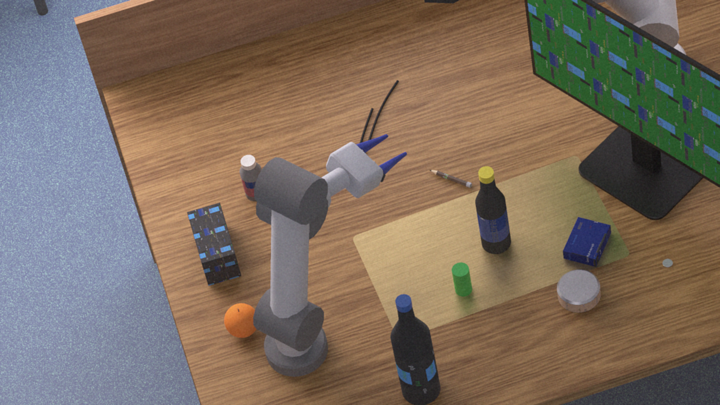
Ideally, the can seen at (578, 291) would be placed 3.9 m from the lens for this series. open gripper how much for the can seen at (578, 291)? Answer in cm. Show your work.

Depth ≈ 508.9 cm
Opposite edges: (557, 290), (600, 290)
Size in pixels = 600 − 557 = 43 px
Focal length ≈ 2590 px
True size = depth × size in pixels / focal length = 508.9 × 43 / 2590 = 8.4 cm
